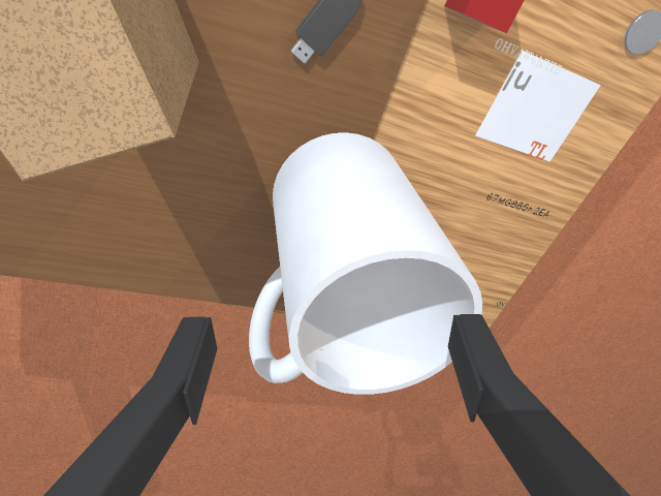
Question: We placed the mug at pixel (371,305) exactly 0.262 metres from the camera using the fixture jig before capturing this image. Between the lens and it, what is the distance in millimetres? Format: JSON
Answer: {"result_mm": 262}

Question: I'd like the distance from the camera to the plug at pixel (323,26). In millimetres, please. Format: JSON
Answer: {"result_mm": 227}

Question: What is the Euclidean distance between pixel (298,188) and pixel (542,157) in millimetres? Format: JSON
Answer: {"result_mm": 176}

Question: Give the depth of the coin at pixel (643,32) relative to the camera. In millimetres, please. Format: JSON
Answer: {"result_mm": 262}

